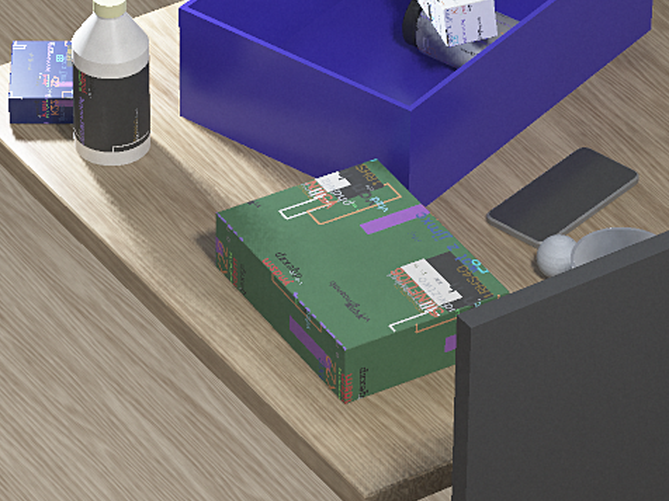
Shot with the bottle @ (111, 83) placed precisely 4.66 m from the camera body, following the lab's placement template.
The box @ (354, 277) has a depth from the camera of 4.49 m.
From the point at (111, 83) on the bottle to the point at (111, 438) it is 0.95 m.
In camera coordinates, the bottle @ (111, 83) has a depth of 4.66 m.
